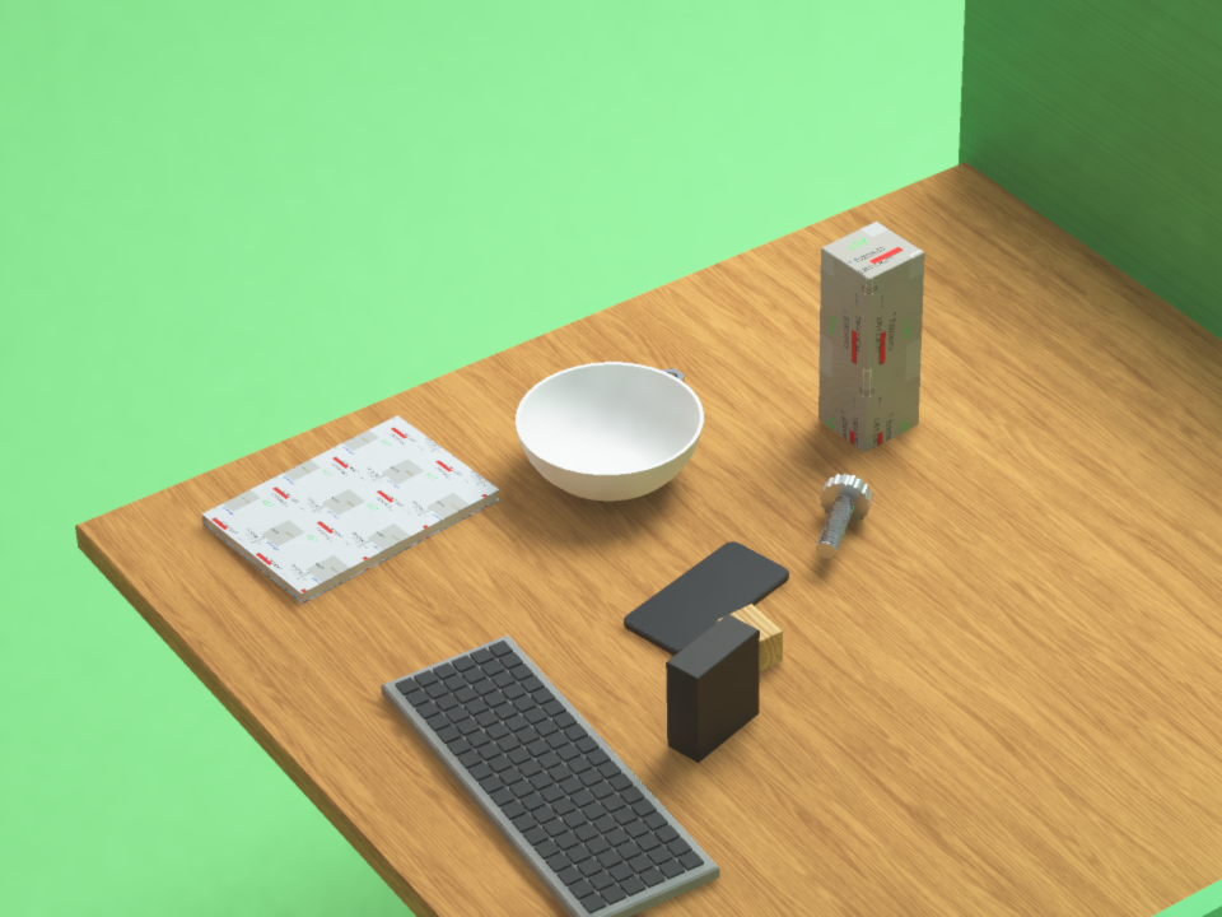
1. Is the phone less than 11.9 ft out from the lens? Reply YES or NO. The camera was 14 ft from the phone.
NO
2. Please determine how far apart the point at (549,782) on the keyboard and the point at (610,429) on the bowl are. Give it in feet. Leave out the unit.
2.2
